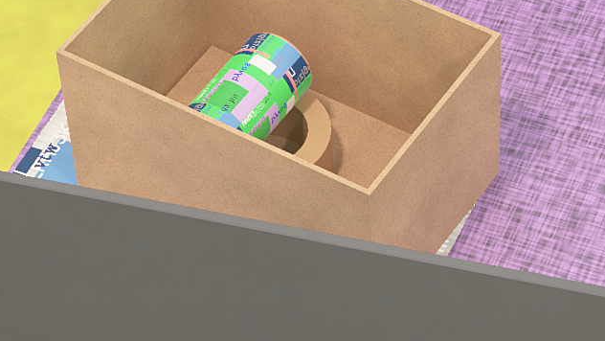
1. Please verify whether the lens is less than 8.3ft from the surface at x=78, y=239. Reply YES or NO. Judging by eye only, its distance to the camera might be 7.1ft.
YES.
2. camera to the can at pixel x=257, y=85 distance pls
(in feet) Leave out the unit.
7.4
